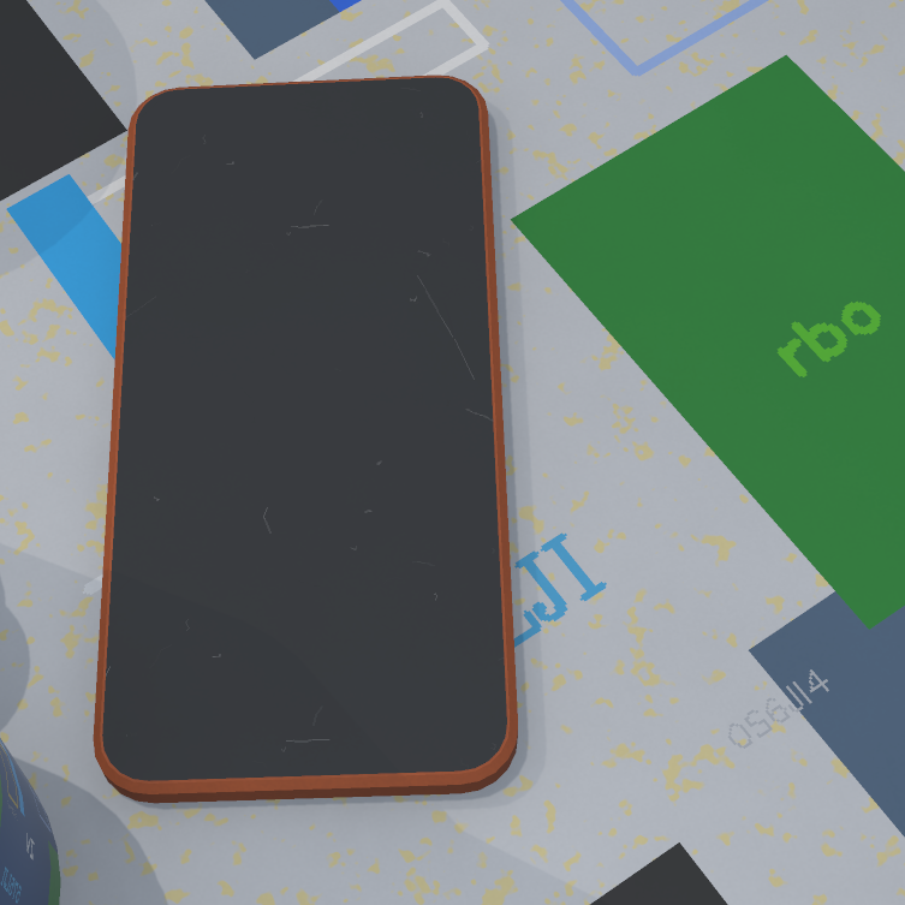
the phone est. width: 7.6 centimetres.
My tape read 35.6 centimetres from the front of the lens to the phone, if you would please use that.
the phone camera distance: 35.6 centimetres.
